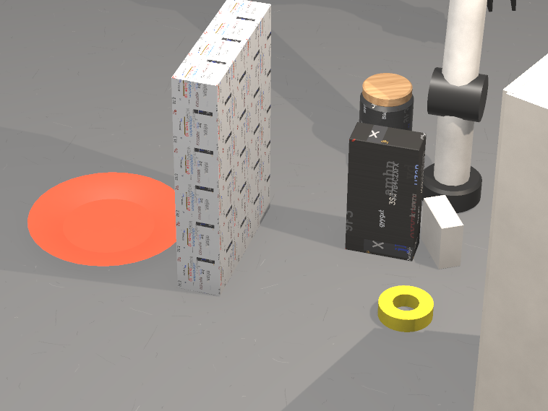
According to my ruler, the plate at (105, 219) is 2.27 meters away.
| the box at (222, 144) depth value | 2.04 meters. |
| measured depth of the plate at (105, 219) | 2.27 meters. |
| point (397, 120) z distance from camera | 2.33 meters. |
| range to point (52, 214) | 2.27 meters. |
